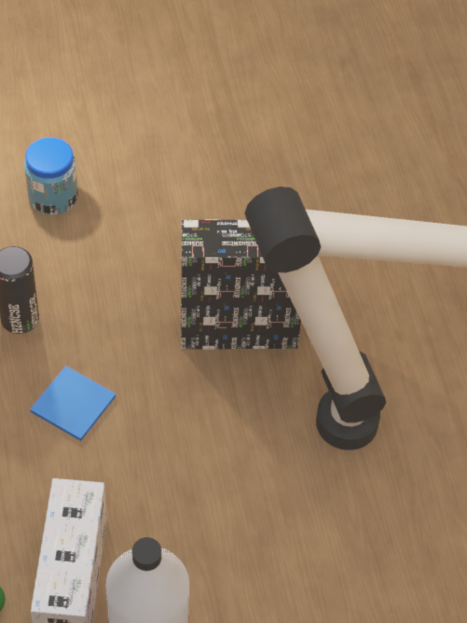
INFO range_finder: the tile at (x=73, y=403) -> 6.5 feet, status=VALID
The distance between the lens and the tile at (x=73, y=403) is 6.5 feet.
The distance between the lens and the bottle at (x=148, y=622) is 5.2 feet.
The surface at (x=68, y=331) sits 6.7 feet from the camera.
